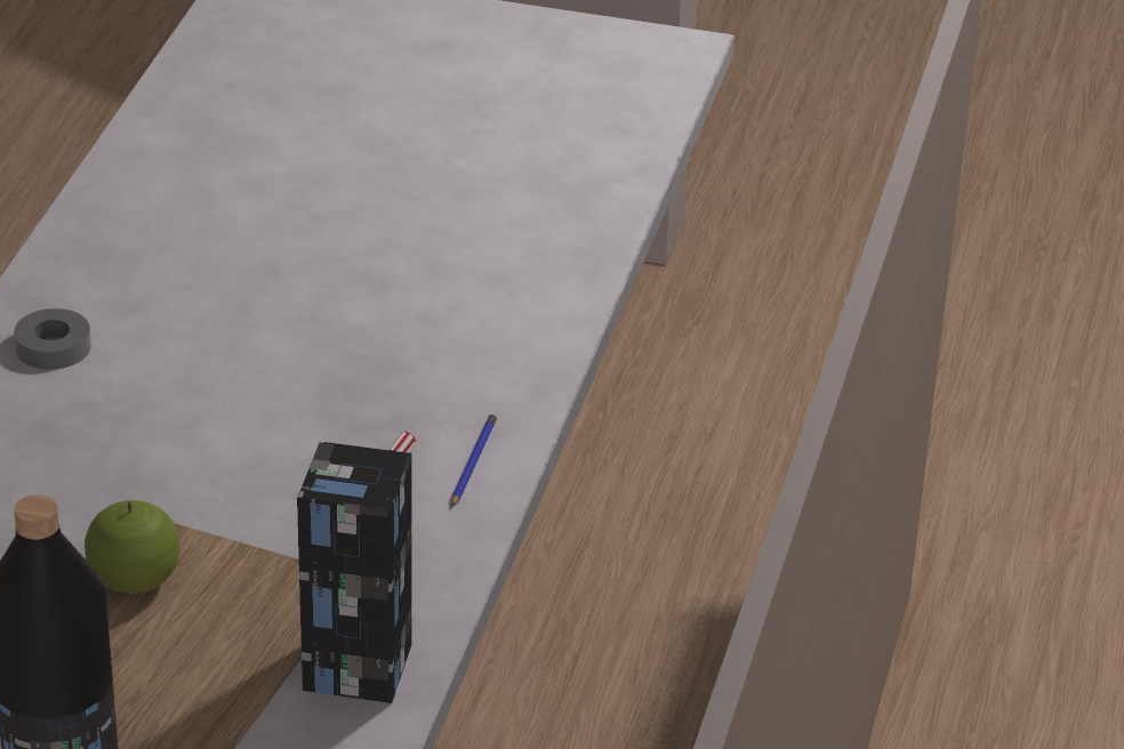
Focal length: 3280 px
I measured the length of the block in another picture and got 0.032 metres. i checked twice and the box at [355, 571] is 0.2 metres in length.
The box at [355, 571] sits 2.4 metres from the camera.
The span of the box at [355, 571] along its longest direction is 0.2 metres.
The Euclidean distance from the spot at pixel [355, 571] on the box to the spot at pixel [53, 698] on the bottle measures 0.3 metres.
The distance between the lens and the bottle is 2.2 metres.
